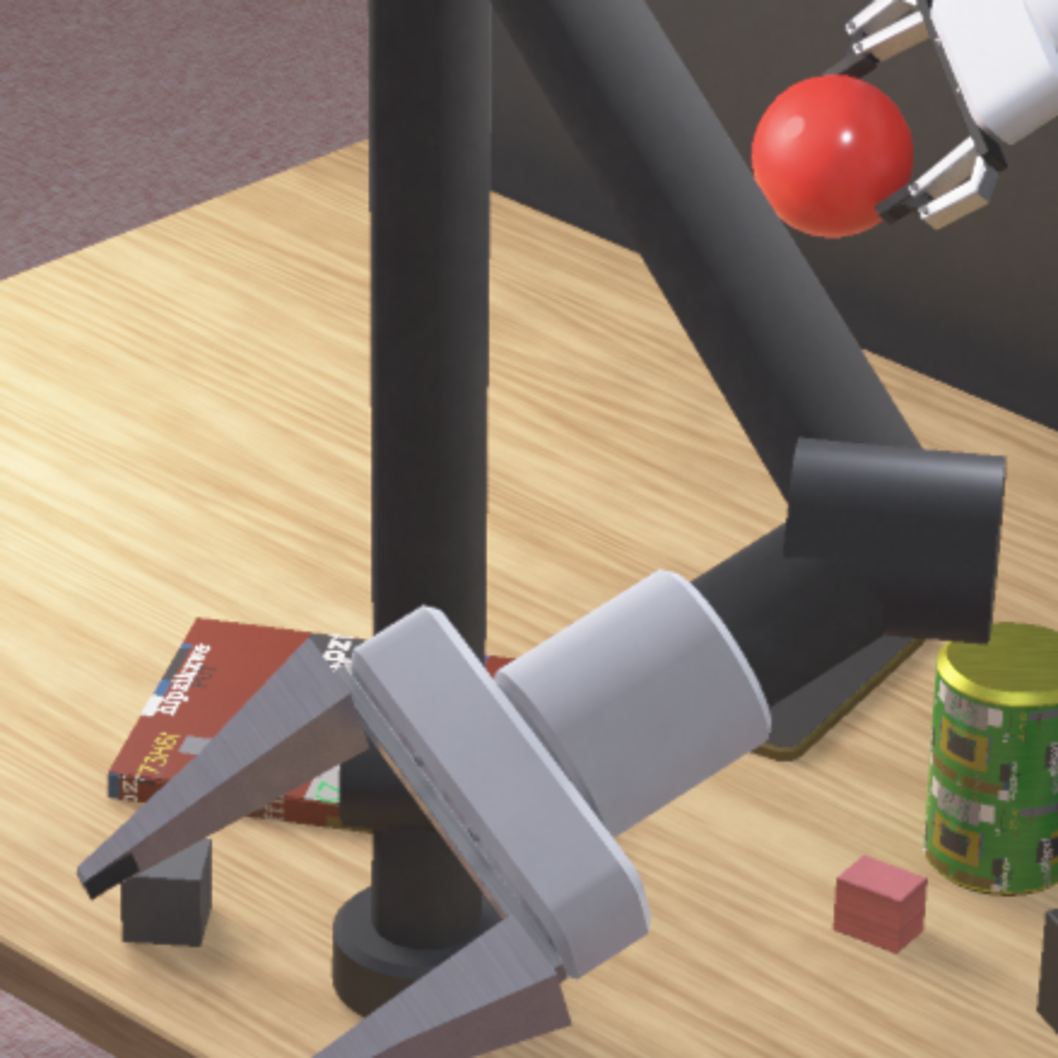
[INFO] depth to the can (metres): 2.24
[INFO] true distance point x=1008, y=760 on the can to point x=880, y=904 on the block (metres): 0.09
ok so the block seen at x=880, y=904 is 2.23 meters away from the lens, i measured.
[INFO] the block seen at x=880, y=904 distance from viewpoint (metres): 2.23
